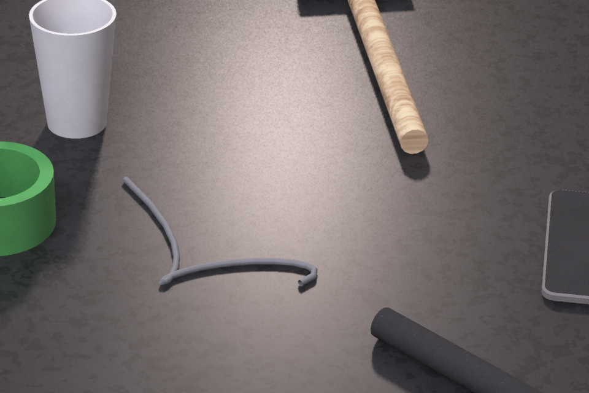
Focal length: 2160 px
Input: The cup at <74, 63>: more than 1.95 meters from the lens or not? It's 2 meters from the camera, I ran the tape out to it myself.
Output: yes
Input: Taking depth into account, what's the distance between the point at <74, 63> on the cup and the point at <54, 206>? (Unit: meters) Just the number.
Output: 0.15
